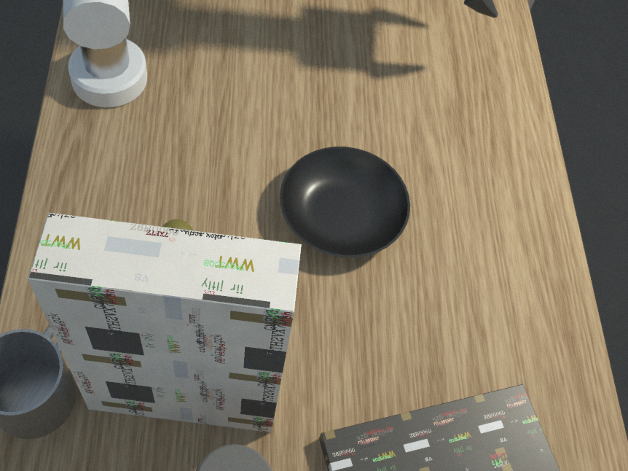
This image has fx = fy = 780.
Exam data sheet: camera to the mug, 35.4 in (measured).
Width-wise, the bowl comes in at 6.7 in.
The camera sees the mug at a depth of 35.4 in.
